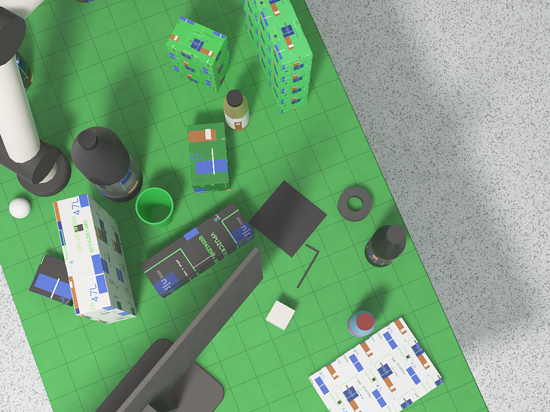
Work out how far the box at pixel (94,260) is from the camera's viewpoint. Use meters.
~1.4 m

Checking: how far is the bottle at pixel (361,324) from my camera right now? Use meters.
~1.52 m

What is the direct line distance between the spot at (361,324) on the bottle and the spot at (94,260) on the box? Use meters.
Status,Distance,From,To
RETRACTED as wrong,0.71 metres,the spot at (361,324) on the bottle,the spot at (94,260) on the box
~0.48 m

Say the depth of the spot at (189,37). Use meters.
~1.59 m

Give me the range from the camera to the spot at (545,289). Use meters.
~2.32 m

